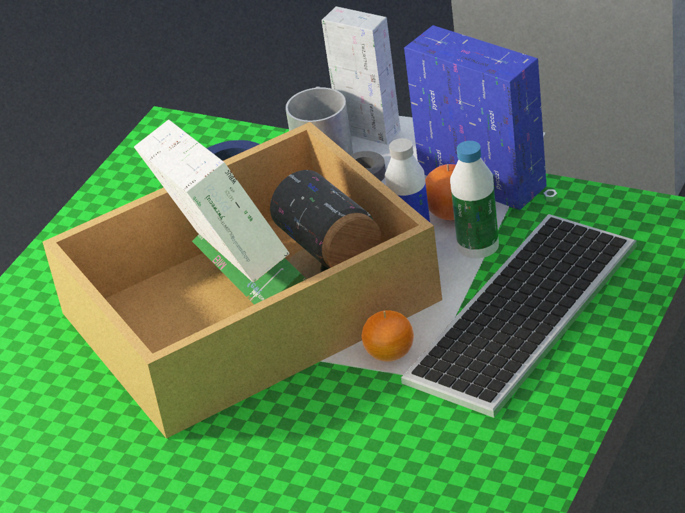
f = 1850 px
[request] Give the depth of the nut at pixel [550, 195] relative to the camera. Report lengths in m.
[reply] approx. 2.5 meters
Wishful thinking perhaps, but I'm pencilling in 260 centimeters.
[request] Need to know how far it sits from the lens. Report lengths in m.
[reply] approx. 2.5 meters
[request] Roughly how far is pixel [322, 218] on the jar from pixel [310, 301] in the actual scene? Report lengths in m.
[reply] approx. 0.12 meters
